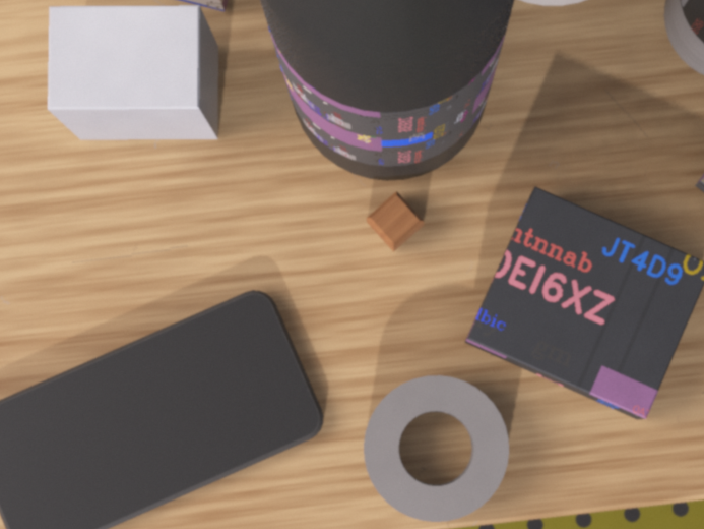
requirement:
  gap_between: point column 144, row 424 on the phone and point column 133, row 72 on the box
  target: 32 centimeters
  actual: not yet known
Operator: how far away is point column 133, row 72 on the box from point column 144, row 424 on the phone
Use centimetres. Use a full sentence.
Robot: As the crow flies, point column 144, row 424 on the phone to point column 133, row 72 on the box is 15.4 centimeters.
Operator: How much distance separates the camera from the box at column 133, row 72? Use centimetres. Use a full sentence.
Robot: The range from the camera to the box at column 133, row 72 is 66 centimeters.
